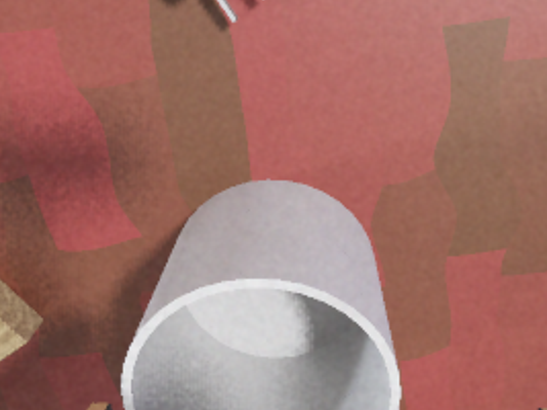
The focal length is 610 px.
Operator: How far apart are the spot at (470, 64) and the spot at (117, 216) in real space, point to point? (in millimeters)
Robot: 155 millimetres
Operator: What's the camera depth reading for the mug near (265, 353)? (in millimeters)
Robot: 282 millimetres
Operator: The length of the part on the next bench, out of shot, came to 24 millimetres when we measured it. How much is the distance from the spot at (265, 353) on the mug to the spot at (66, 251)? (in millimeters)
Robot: 99 millimetres
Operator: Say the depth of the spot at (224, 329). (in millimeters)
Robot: 278 millimetres
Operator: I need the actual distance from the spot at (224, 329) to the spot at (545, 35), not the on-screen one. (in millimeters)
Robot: 180 millimetres
